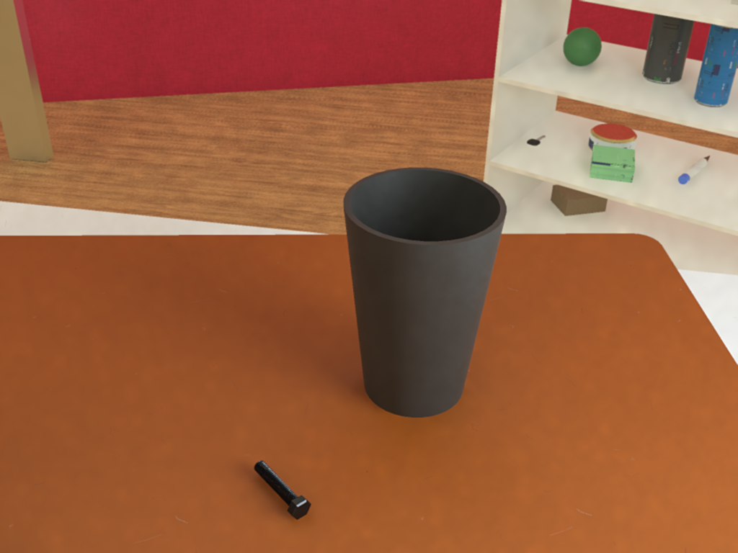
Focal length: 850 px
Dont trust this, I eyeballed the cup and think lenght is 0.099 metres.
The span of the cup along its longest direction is 0.125 metres.
